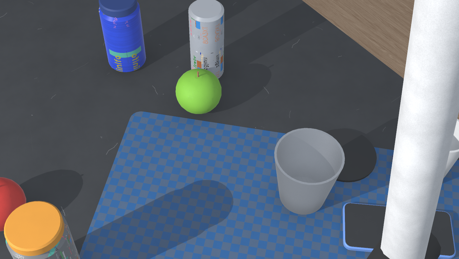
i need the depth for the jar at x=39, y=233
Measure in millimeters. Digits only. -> 700
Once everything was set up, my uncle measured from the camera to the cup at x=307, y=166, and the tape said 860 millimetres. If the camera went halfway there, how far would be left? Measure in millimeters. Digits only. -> 430
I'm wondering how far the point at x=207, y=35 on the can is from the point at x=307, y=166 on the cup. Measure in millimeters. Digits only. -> 235
